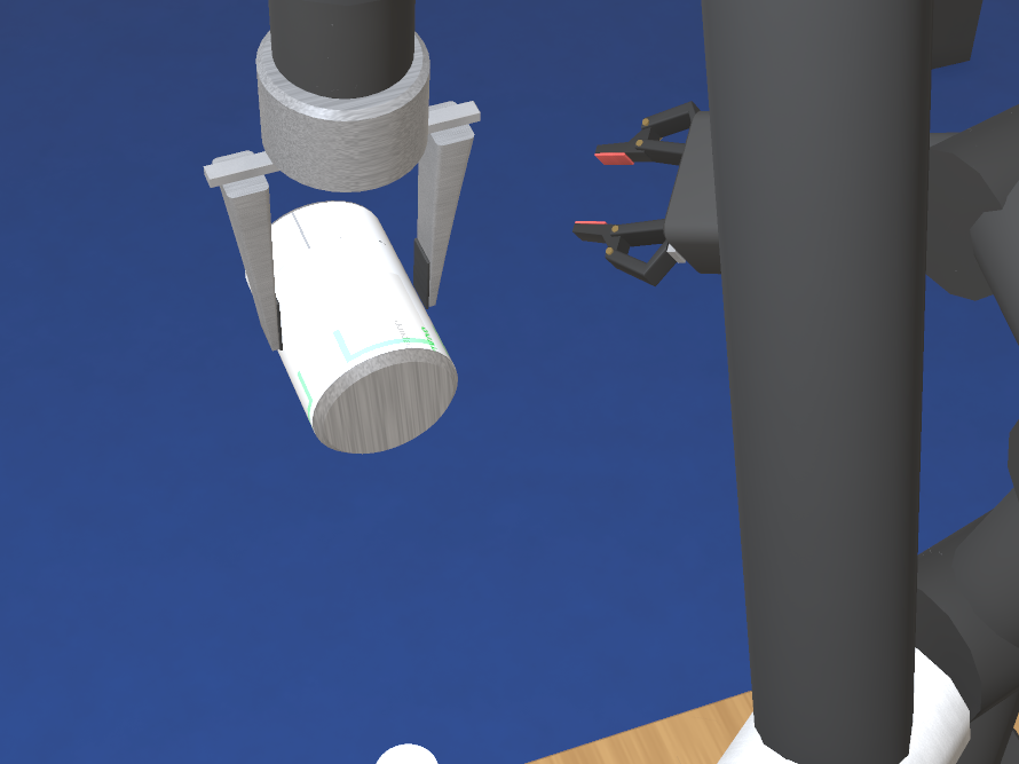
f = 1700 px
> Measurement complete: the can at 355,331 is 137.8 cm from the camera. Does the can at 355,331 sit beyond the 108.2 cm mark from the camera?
yes
